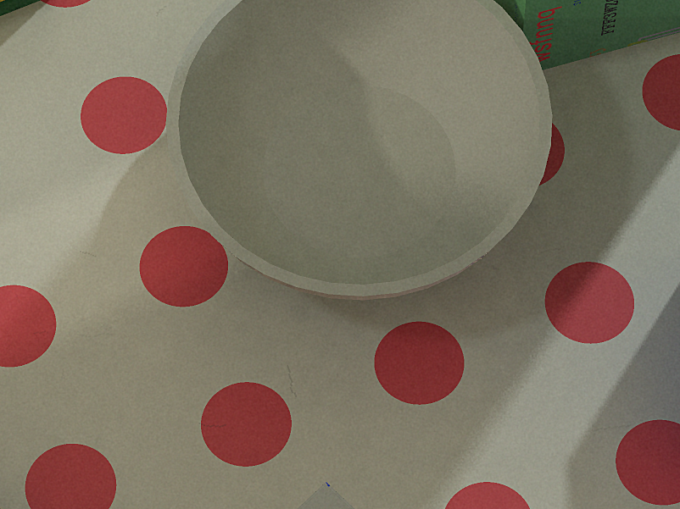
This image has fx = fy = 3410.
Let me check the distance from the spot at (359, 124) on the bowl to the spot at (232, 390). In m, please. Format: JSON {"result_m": 0.076}
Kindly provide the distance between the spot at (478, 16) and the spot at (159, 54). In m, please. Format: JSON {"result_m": 0.084}
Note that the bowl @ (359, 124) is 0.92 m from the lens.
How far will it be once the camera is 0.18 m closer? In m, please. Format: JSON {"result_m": 0.74}
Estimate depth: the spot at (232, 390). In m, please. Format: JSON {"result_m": 0.893}
